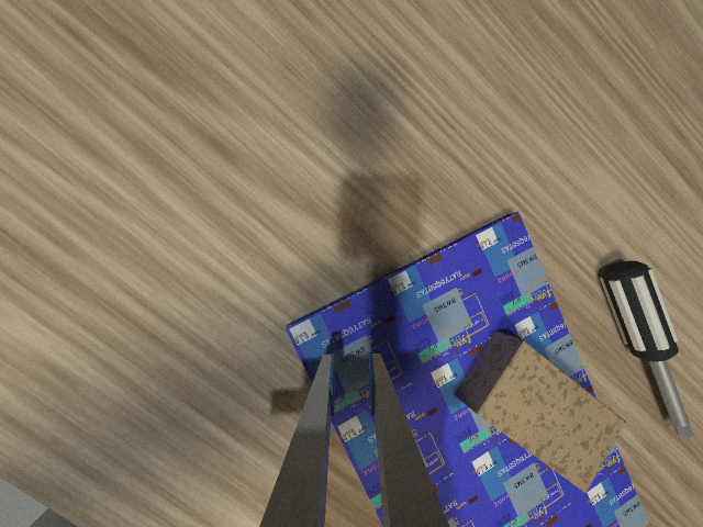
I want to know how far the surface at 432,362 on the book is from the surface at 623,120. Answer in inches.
9 inches.
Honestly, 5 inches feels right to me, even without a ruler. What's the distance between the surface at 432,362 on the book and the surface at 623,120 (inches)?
9 inches.
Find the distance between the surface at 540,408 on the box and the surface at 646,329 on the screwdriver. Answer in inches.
4 inches.
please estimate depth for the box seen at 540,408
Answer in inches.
6 inches.
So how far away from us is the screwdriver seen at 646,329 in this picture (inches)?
8 inches.
